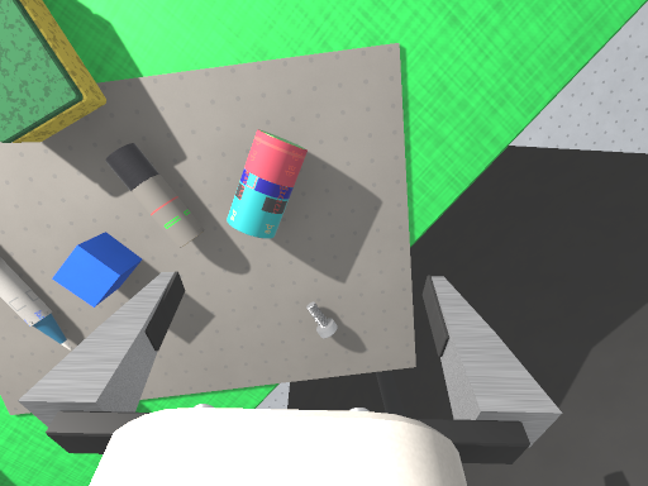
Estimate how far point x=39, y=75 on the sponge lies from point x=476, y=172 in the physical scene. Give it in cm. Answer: 27
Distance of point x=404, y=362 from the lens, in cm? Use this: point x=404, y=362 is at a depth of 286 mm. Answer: 28.6
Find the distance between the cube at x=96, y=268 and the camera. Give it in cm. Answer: 22.3
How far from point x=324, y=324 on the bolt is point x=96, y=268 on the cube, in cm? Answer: 15.8
